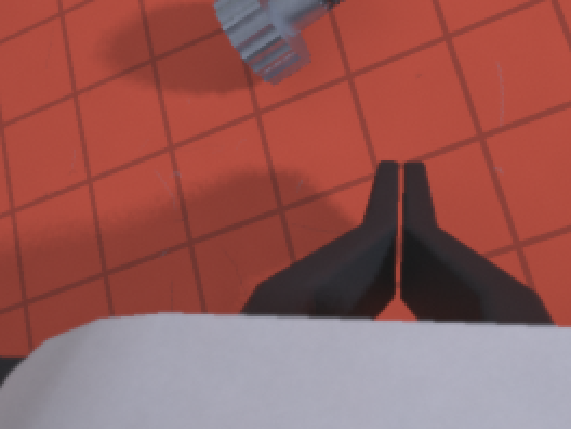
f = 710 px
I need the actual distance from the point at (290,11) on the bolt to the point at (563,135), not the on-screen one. roughly 66 mm
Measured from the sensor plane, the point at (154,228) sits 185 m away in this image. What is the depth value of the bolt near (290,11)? 156 mm or so.
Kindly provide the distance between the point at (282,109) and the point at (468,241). 56 mm
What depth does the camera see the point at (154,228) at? 185 m can't be right. It looks like about 185 mm.
